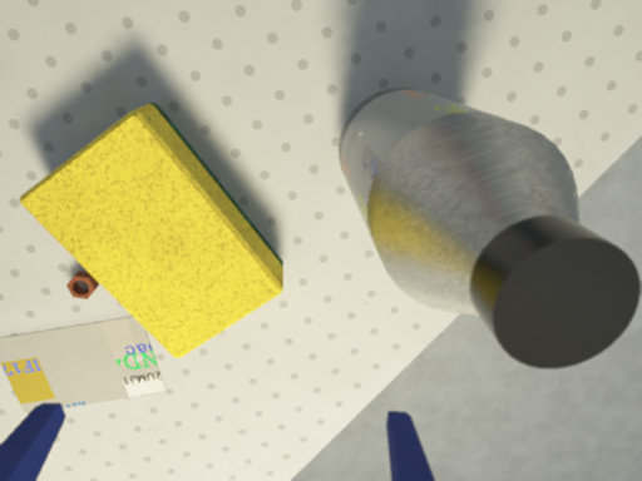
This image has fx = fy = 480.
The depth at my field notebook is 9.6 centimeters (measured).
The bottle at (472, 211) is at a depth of 11 centimeters.
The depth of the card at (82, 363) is 28 centimeters.
